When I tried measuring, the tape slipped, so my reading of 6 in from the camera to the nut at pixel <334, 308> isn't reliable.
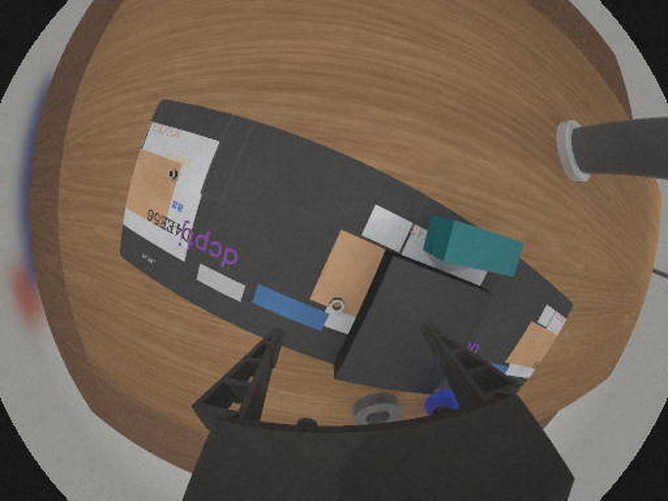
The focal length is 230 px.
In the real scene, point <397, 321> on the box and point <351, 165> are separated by 5.7 in, point to point.
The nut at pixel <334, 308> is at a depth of 8.3 in.
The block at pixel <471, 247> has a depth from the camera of 6.3 in.
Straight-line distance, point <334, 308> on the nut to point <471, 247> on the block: 5.3 in.
